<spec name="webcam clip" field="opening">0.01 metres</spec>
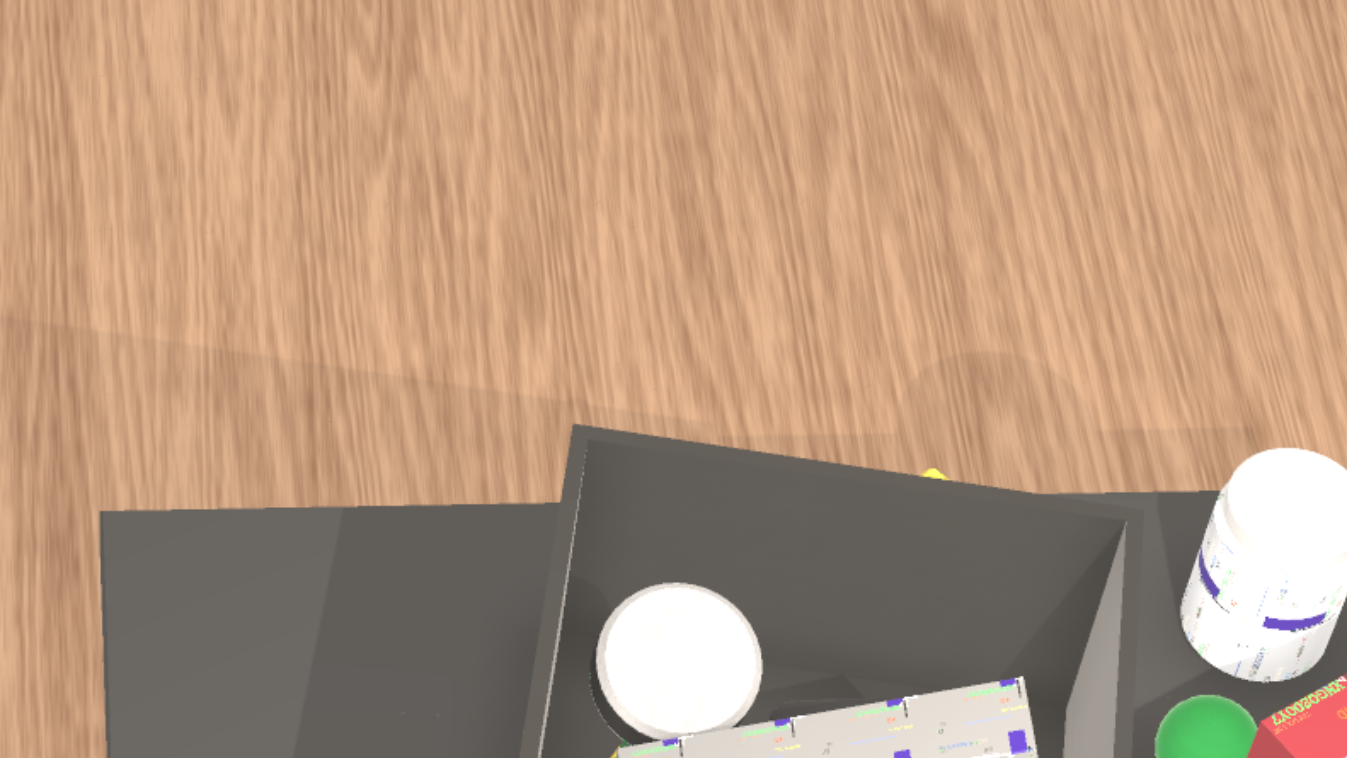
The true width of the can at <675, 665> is 0.09 metres.
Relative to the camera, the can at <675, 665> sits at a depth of 2.07 metres.
